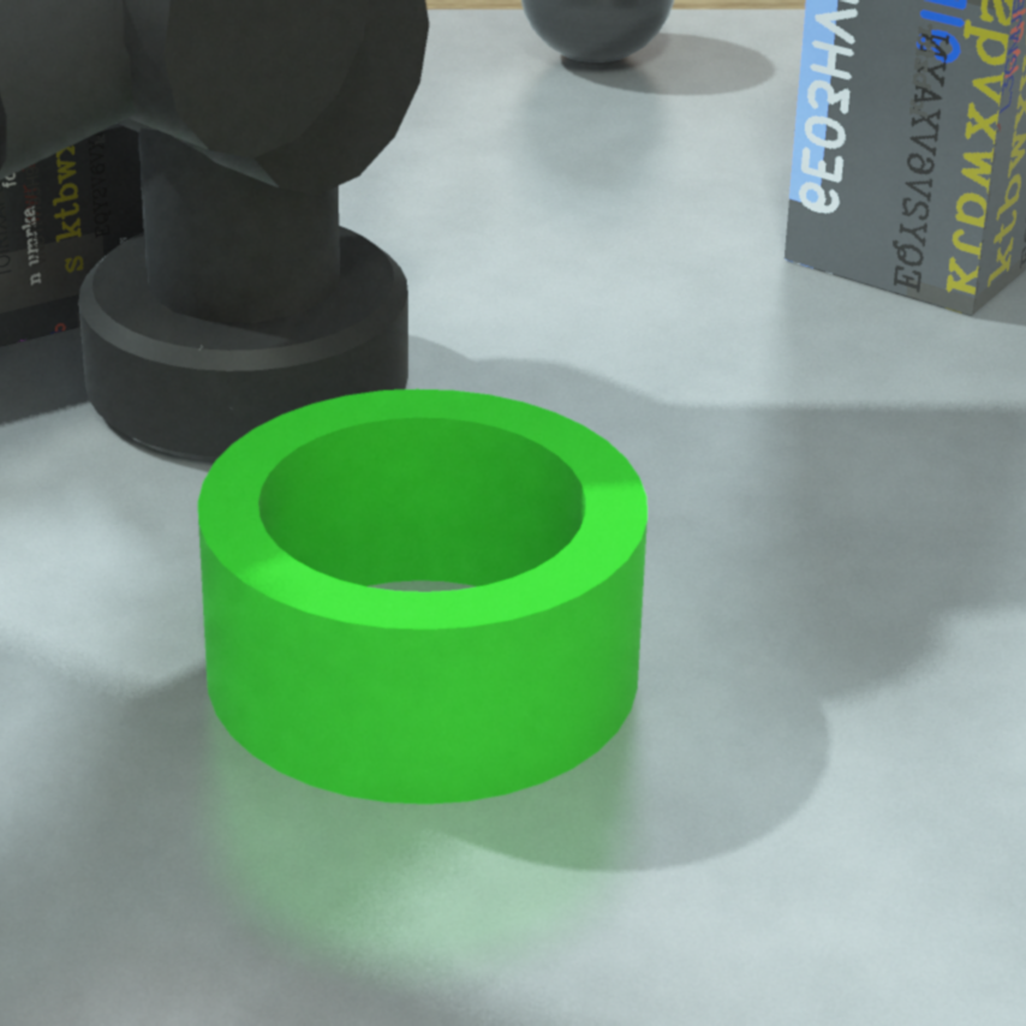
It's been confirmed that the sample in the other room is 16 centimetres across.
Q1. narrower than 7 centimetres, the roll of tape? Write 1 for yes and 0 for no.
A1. 0

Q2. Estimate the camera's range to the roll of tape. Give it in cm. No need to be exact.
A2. 56 centimetres

